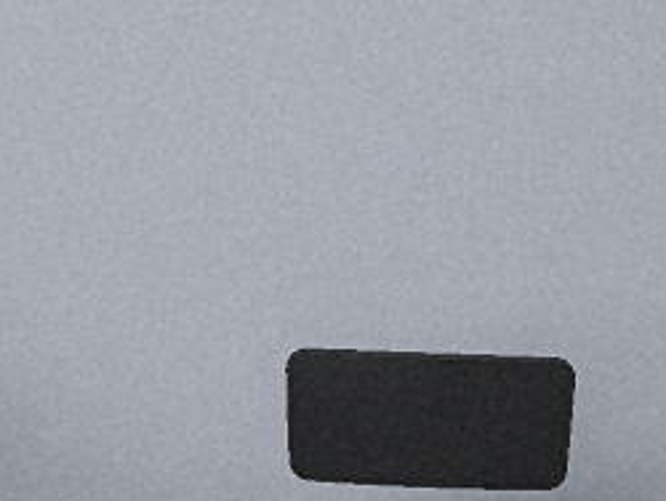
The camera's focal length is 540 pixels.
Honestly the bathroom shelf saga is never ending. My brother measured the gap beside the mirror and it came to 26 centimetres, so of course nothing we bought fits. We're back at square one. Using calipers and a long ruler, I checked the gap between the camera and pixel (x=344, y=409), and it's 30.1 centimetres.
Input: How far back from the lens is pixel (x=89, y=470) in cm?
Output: 35 centimetres
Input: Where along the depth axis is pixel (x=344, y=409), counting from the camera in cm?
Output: 30.1 centimetres
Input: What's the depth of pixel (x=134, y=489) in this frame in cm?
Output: 34.1 centimetres
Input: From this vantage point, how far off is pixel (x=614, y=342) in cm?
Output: 27.8 centimetres
